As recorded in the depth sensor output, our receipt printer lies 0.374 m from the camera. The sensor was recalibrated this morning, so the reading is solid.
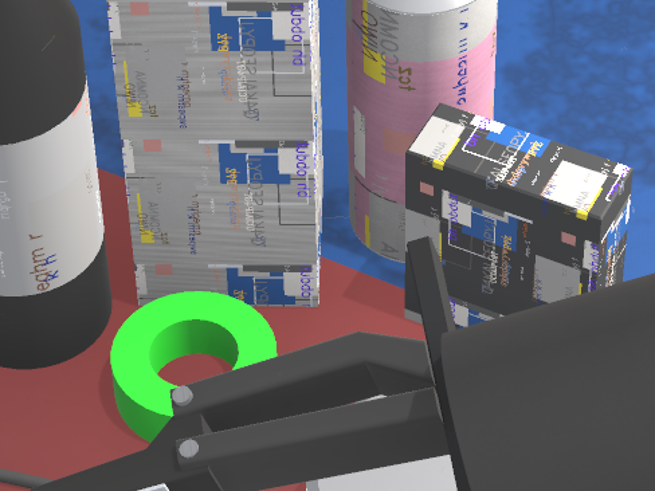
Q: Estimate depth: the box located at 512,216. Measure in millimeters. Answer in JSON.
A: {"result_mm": 916}
